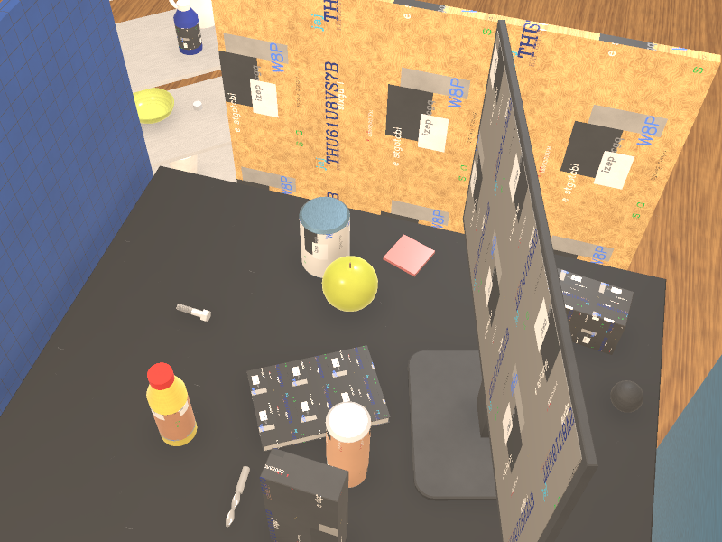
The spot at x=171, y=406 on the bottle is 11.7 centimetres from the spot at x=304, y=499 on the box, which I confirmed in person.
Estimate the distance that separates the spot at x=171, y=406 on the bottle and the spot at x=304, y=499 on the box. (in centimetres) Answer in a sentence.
The answer is 11.7 centimetres.
